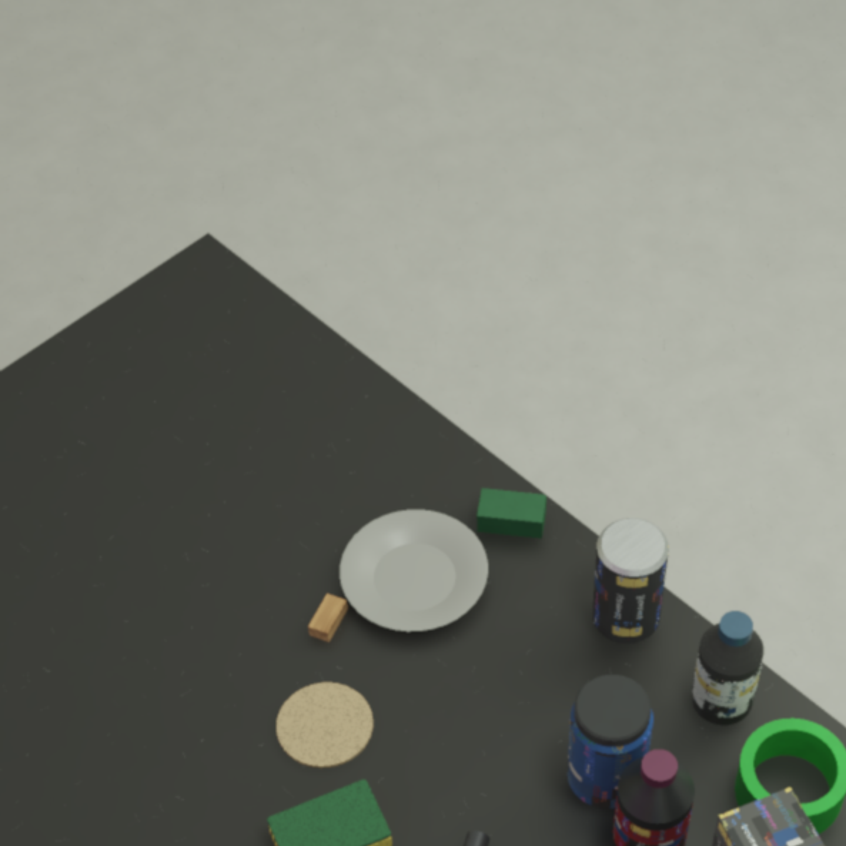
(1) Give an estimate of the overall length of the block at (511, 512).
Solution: 7 cm.
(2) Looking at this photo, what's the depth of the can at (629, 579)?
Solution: 164 cm.
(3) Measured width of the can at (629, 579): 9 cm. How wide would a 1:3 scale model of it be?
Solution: 3 cm.
